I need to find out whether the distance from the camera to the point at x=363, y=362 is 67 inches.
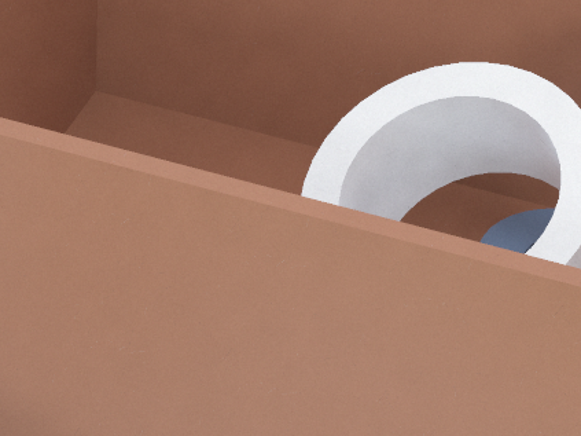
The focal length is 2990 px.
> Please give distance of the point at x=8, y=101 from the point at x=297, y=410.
9.5 inches
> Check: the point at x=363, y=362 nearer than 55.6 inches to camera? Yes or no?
Yes
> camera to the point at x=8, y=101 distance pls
45 inches
